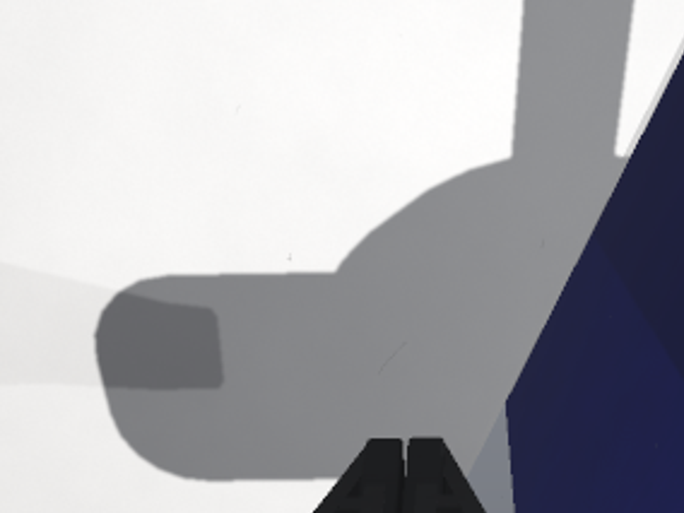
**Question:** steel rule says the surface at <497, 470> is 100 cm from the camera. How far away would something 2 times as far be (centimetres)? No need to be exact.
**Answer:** 200

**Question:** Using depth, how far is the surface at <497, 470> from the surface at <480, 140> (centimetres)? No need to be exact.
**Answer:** 91

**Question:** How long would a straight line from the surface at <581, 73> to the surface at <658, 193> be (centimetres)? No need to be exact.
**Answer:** 54

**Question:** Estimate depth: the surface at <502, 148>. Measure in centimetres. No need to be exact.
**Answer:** 15

